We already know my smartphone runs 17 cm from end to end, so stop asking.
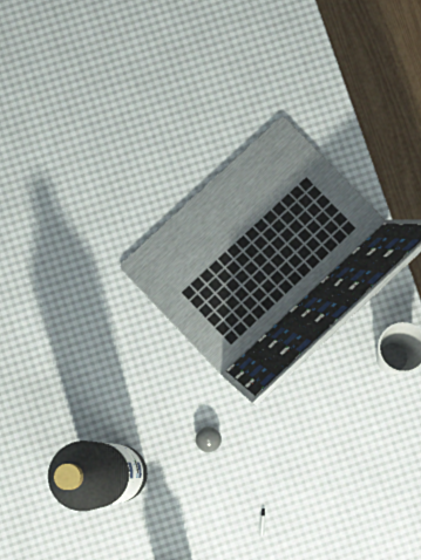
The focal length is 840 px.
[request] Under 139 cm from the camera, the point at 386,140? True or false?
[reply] False
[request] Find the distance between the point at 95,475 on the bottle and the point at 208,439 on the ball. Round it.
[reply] 26 cm
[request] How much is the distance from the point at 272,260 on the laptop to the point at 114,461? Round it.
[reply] 43 cm
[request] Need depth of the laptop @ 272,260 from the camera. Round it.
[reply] 130 cm
